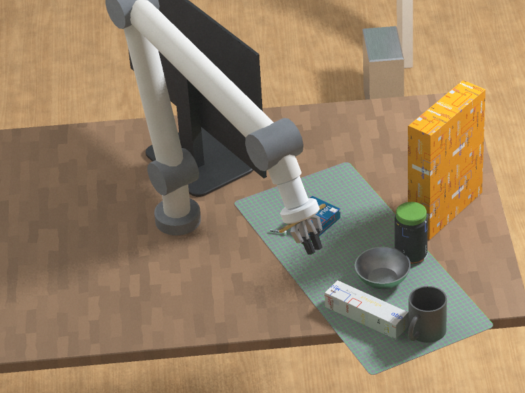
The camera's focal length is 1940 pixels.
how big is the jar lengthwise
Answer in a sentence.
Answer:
Along its longest axis, the jar measures 0.4 feet.
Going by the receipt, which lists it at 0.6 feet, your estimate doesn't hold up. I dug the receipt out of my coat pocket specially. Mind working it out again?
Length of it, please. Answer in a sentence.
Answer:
The longest visible dimension of the jar is 0.6 feet.
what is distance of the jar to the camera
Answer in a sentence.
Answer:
The distance from the camera to the jar is 18 feet.
